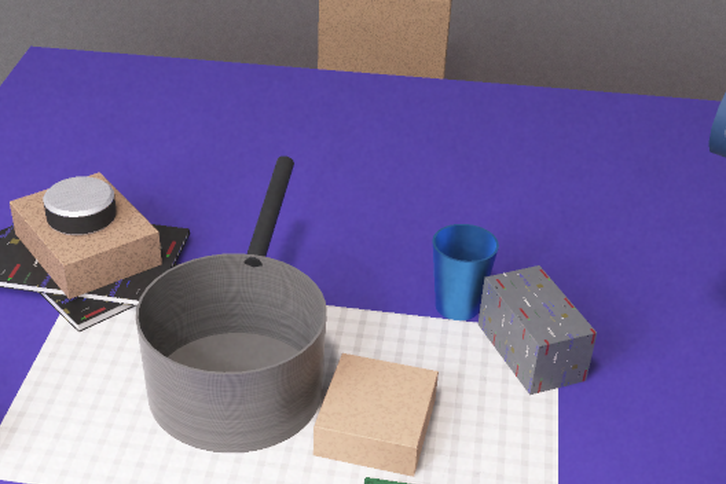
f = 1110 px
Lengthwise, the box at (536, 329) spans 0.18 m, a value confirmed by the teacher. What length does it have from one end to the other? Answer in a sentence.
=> No need to estimate: it's 0.18 m.
